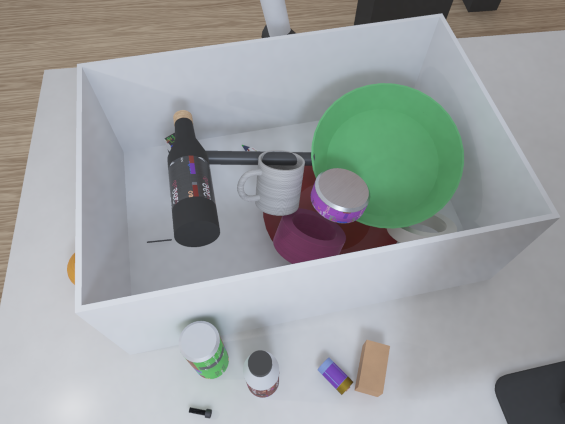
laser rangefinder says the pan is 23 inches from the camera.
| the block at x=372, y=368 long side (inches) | 2 |
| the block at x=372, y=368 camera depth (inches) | 20 |
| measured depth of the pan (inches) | 23 |
